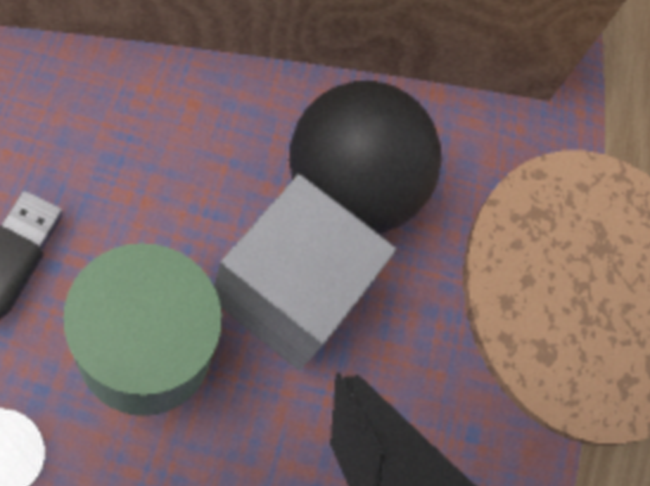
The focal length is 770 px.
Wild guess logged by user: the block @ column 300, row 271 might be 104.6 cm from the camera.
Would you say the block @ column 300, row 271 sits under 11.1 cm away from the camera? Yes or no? No.
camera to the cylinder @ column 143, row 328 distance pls The depth of the cylinder @ column 143, row 328 is 16 cm.
